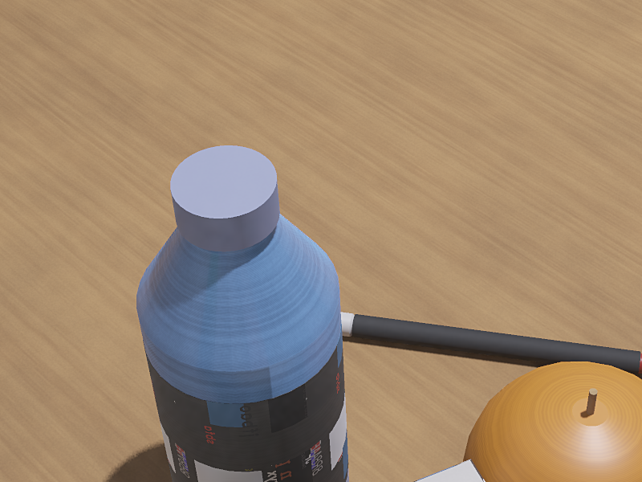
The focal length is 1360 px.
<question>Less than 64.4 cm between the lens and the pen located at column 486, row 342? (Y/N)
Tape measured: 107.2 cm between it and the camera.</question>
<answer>N</answer>
